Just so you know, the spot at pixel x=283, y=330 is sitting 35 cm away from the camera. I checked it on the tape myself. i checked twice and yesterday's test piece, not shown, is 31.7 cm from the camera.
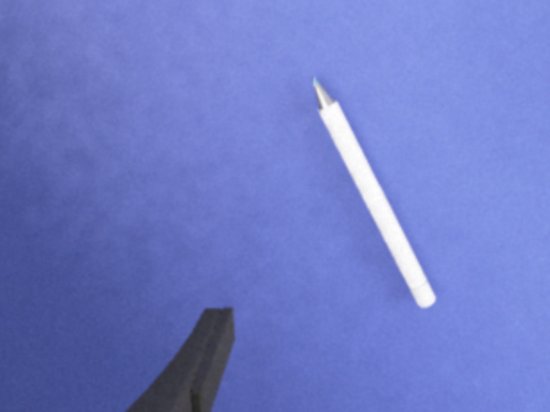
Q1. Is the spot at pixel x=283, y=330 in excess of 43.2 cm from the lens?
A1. No.

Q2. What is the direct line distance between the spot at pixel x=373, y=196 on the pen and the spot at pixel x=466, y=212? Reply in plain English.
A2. A string stretched from the spot at pixel x=373, y=196 on the pen to the spot at pixel x=466, y=212 would measure 5 cm.

